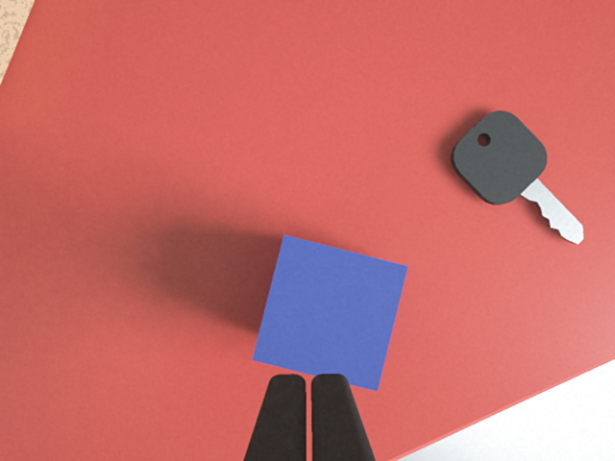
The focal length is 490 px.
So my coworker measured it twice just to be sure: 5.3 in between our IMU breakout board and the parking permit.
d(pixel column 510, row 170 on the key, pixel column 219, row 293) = 3.6 in
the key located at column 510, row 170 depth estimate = 5.6 in
